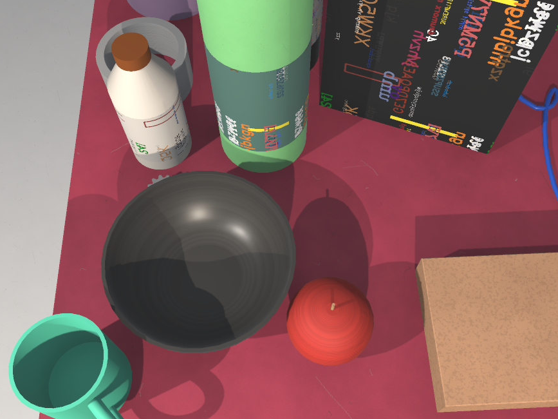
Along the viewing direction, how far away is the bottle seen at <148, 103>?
around 51.5 centimeters
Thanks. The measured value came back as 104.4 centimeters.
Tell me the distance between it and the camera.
104.4 centimeters
